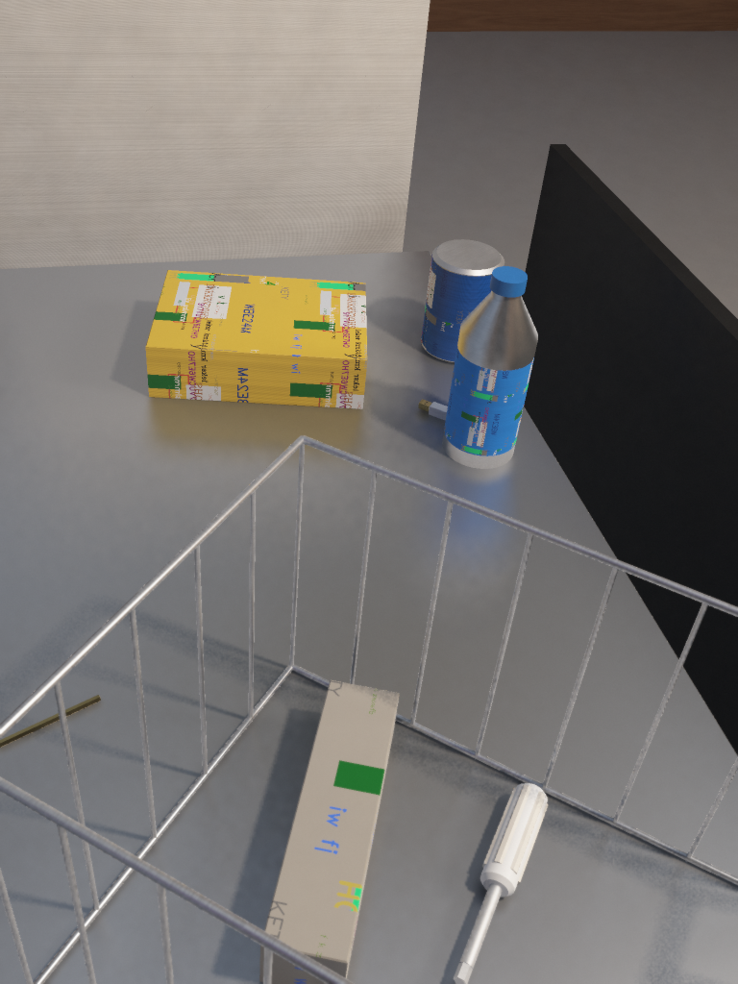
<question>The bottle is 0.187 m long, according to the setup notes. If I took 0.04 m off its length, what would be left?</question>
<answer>0.147 m</answer>
